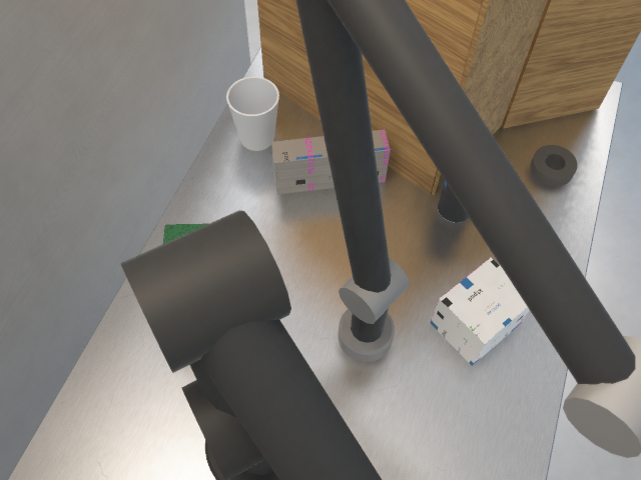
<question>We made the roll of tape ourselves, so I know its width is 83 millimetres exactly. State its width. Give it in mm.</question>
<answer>83 millimetres wide.</answer>
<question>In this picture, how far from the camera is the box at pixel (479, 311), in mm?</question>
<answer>1099 millimetres from the camera.</answer>
